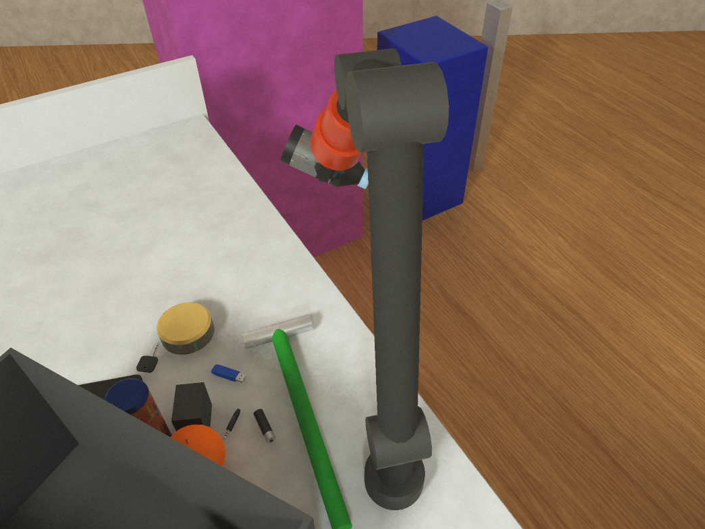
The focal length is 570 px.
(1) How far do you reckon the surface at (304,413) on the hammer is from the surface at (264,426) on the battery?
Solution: Between the surface at (304,413) on the hammer and the surface at (264,426) on the battery, the distance is 5.8 centimetres.
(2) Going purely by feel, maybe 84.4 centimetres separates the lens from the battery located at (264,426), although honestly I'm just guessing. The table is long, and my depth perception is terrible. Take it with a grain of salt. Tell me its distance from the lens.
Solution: The range from the camera to the battery located at (264,426) is 80.7 centimetres.
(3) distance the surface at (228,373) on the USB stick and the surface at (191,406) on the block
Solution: Measured point to point, the surface at (228,373) on the USB stick and the surface at (191,406) on the block are 10.2 centimetres apart.
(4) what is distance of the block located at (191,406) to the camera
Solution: Seen from the camera, the block located at (191,406) lies at a depth of 77.9 centimetres.
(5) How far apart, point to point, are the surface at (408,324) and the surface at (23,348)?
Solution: Between the surface at (408,324) and the surface at (23,348), the distance is 69.6 centimetres.
